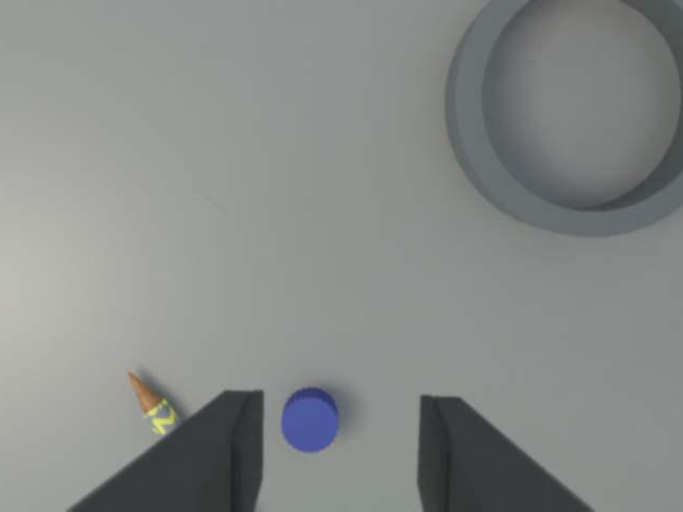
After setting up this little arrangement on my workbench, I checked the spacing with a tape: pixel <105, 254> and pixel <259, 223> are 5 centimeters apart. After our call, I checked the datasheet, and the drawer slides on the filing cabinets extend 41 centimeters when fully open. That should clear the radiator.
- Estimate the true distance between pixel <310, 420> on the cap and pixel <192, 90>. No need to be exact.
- approx. 11 centimeters
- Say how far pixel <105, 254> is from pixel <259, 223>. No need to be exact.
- 5 centimeters
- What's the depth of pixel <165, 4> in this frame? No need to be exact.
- approx. 24 centimeters
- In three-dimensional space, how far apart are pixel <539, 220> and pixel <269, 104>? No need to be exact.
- approx. 9 centimeters
